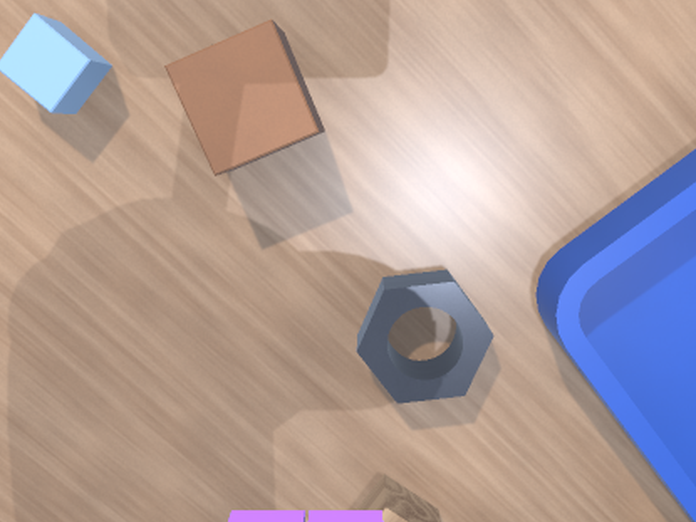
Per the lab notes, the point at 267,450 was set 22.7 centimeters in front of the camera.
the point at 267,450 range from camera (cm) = 22.7
